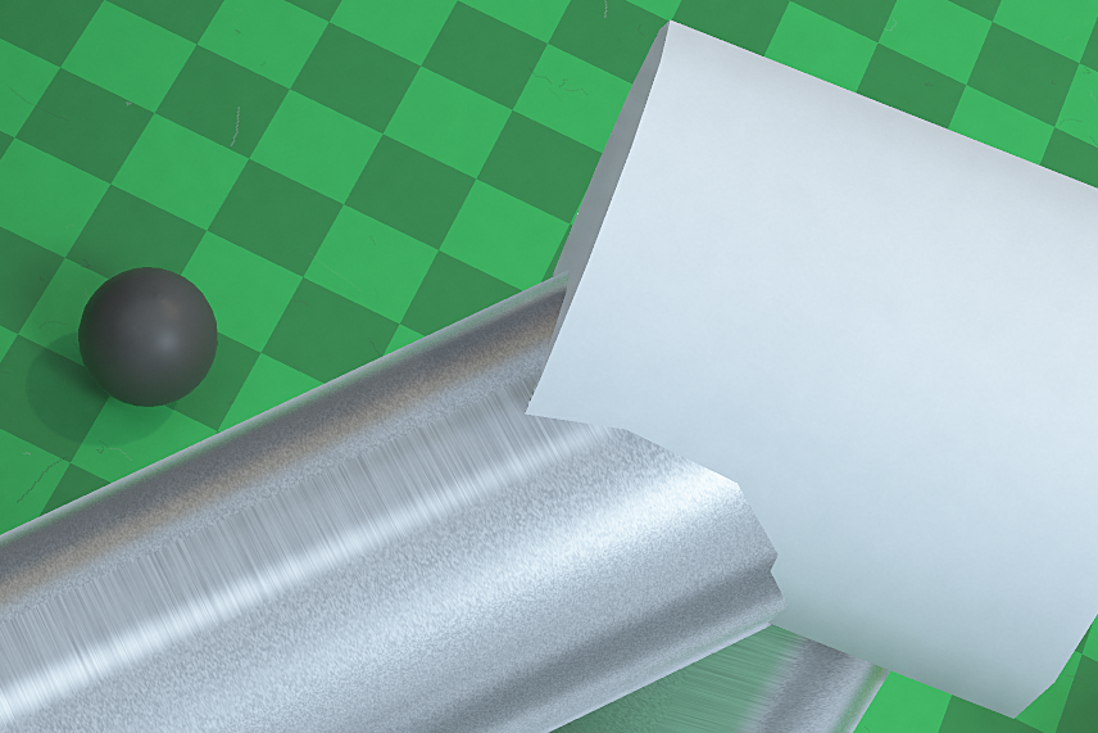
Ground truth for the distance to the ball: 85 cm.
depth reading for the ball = 85 cm
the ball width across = 3.4 cm
